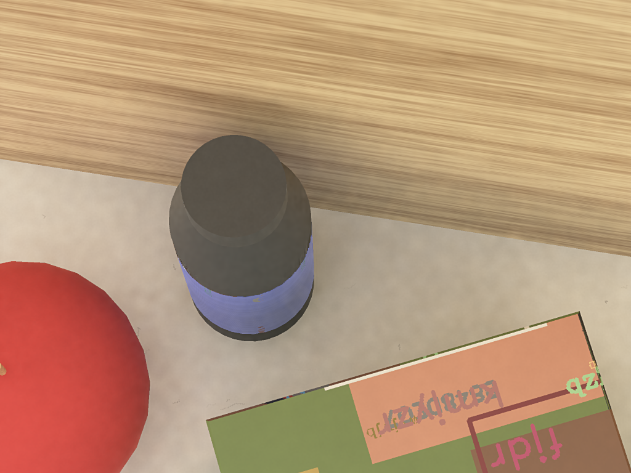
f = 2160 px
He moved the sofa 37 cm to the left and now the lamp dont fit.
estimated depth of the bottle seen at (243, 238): 61.3 cm
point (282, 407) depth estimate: 65.4 cm
